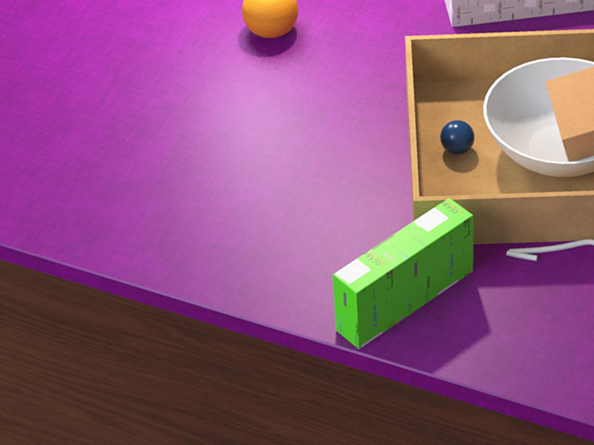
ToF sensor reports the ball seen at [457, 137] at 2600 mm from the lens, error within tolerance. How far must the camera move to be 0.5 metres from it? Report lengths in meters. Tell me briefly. Going by the figure you gave, it's 2.1 metres.
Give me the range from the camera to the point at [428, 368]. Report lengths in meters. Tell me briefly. 2.38 metres.
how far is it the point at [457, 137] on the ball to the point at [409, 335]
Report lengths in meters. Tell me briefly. Straight line: 0.31 metres.
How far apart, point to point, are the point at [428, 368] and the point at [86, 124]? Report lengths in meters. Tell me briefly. It comes to 0.61 metres.
